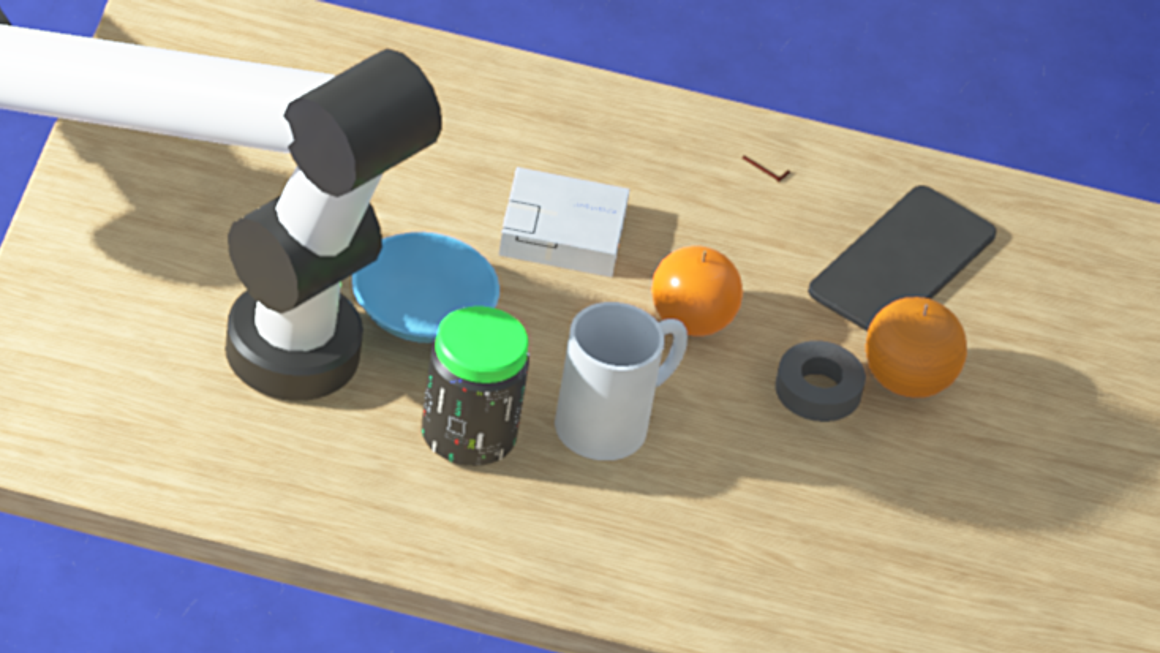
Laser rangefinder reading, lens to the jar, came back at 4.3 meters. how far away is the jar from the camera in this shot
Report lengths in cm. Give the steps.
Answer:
Depth = 430.0 cm (as stated)
Answer: 430.0 cm
